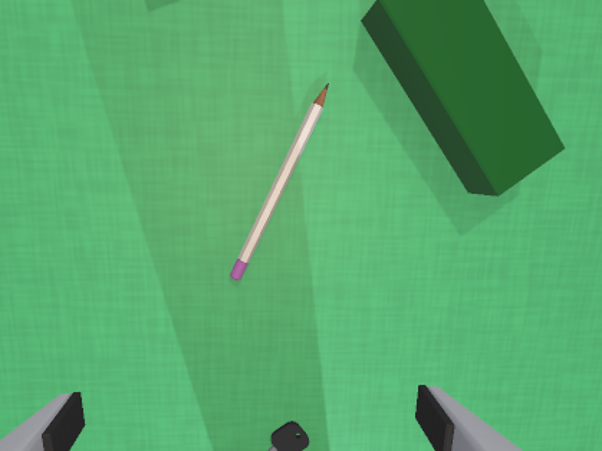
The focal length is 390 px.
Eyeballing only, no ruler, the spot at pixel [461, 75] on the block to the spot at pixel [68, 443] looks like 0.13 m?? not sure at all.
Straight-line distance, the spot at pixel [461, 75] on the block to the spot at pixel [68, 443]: 0.22 m.
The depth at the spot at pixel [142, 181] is 0.22 m.
